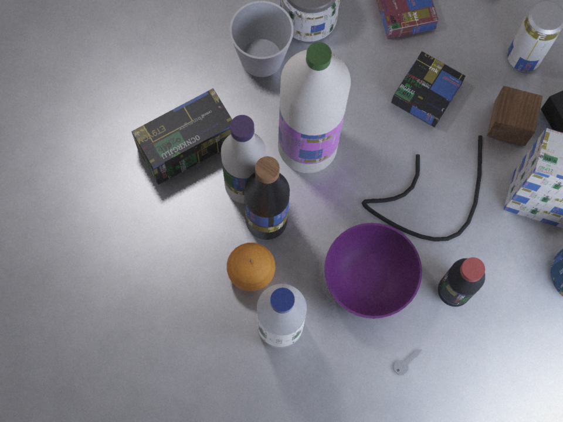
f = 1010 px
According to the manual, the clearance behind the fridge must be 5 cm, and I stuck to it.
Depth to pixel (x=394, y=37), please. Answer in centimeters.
154 cm
